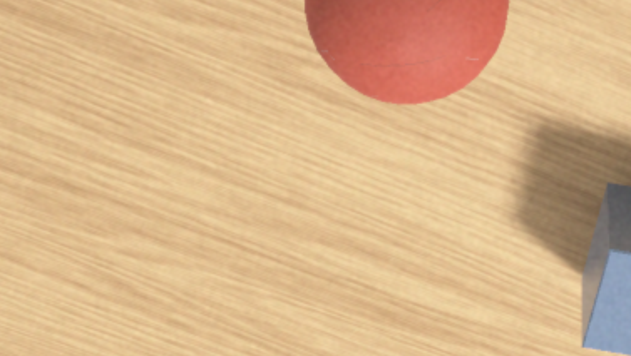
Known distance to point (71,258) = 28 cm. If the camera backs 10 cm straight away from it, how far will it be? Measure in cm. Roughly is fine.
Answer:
38 cm
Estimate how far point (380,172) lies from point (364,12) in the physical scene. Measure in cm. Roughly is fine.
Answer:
7 cm
